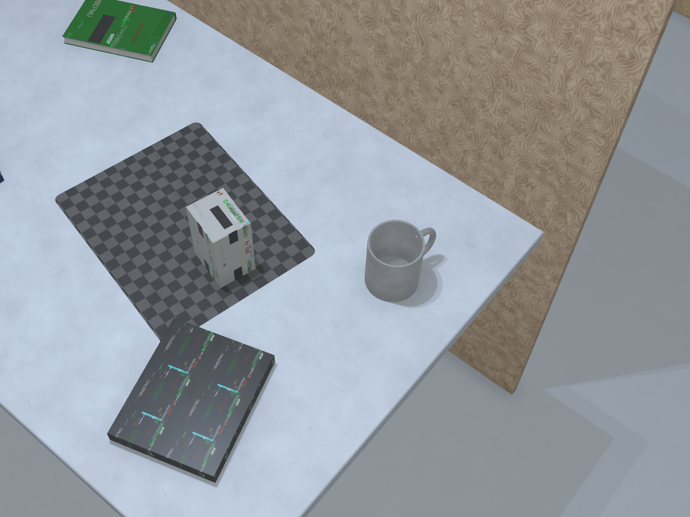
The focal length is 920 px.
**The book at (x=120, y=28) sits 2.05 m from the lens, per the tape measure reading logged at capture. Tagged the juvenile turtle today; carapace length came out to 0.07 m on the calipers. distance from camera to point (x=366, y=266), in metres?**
around 1.68 m

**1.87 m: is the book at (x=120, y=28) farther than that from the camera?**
yep

